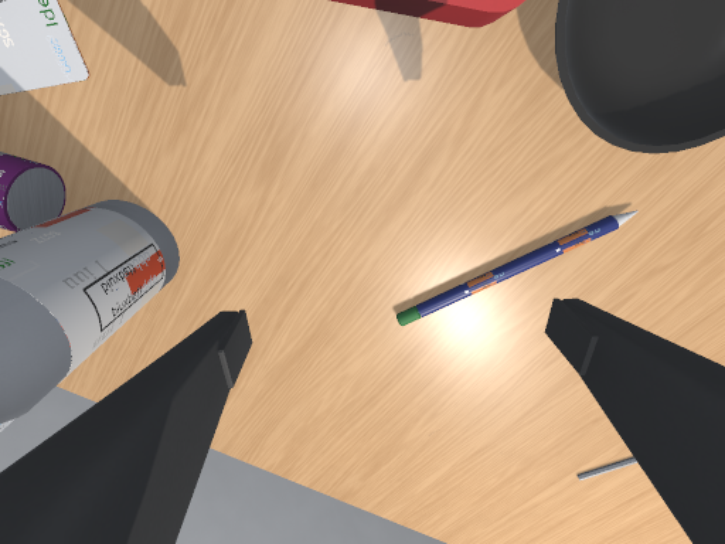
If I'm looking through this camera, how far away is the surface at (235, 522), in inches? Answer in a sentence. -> The distance from the camera to the surface at (235, 522) is 15.3 in.
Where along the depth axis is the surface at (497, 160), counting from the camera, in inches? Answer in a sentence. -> Seen from the camera, the surface at (497, 160) lies at a depth of 6.4 in.
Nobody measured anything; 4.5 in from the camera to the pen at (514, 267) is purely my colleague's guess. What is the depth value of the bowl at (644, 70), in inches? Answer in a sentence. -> The z-distance from the camera to the bowl at (644, 70) is 5.6 in.
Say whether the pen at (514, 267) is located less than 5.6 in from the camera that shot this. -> no
